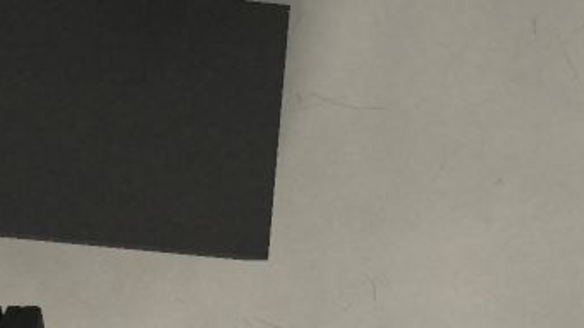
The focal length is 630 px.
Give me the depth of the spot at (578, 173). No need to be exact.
29 centimetres
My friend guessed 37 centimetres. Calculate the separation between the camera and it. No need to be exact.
29 centimetres
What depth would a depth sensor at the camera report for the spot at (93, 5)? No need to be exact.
17 centimetres
